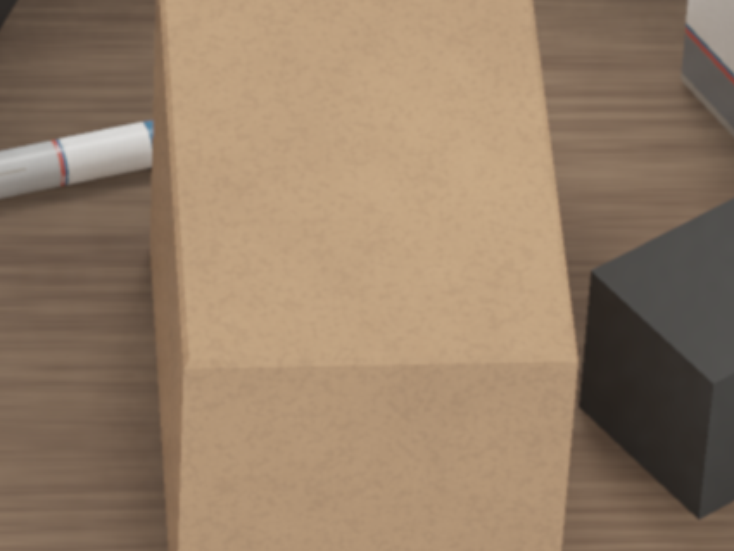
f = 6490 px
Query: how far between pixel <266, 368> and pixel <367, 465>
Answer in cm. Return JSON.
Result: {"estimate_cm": 2.5}
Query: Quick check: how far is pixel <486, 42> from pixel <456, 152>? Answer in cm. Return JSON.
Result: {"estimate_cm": 2.5}
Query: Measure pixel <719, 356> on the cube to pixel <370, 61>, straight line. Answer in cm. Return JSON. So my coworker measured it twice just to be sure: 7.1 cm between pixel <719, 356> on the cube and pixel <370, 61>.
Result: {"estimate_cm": 7.1}
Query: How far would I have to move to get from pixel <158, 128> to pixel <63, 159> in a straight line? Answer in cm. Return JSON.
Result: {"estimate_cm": 4.6}
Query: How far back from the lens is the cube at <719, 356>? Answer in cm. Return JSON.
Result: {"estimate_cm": 100.7}
